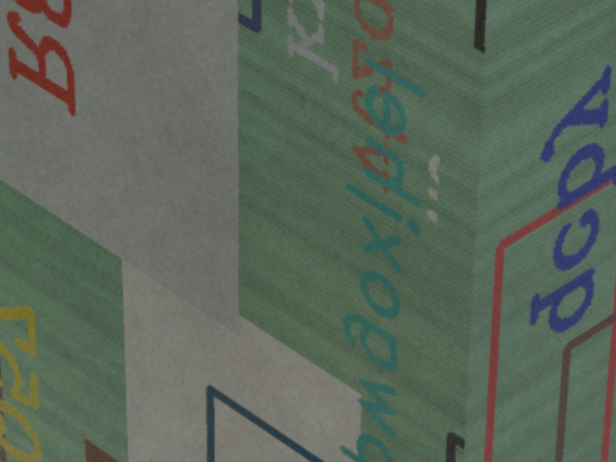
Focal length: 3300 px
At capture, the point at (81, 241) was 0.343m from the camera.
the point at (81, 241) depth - 0.343m
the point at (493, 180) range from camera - 0.292m
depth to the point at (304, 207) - 0.311m
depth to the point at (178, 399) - 0.342m
